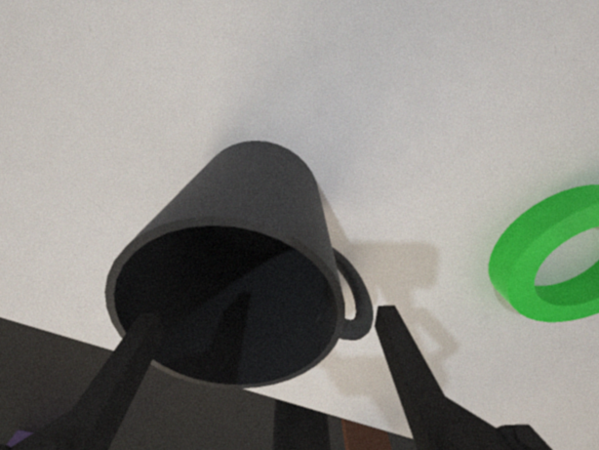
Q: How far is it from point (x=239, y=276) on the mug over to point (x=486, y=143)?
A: 18.7 cm
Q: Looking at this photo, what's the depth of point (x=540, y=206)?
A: 19.8 cm
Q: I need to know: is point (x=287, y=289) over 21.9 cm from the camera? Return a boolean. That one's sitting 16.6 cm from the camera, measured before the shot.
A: false
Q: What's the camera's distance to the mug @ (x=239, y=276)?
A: 18.1 cm
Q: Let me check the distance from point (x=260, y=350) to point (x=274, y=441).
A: 37.8 cm
